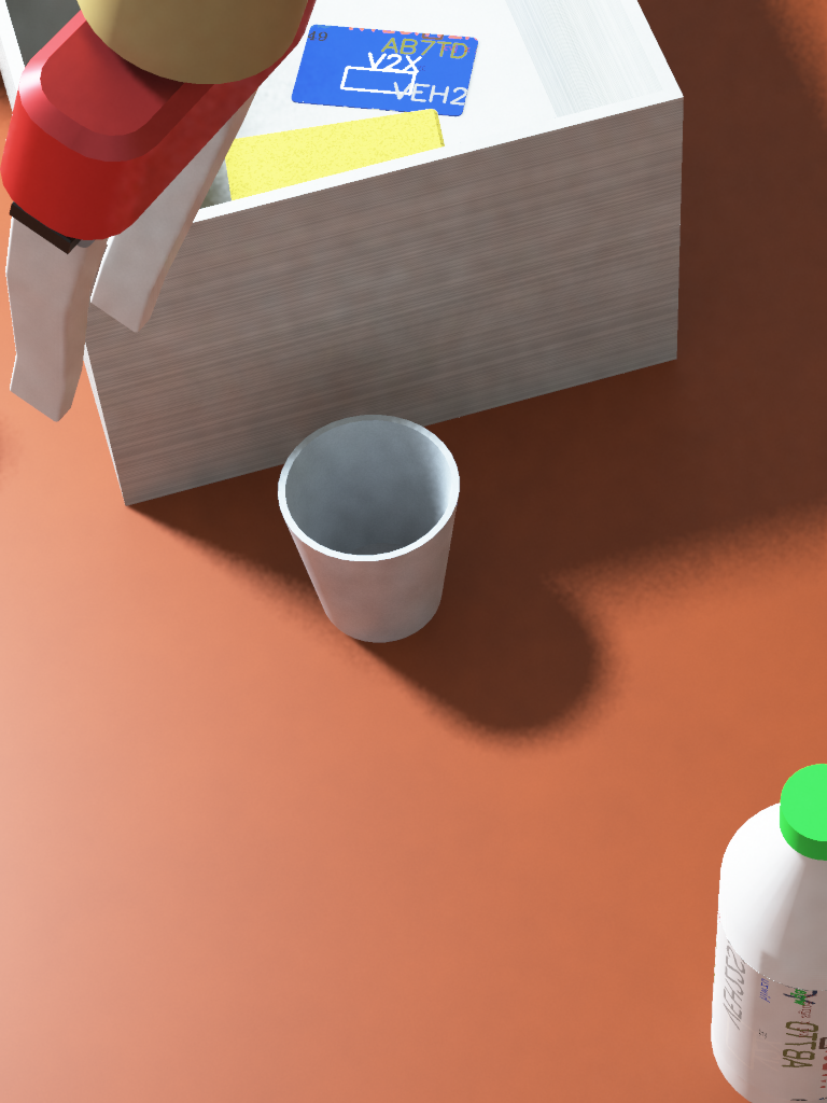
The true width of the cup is 0.07 m.
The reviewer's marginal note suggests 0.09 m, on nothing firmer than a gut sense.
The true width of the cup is 0.07 m.
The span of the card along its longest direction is 0.09 m.
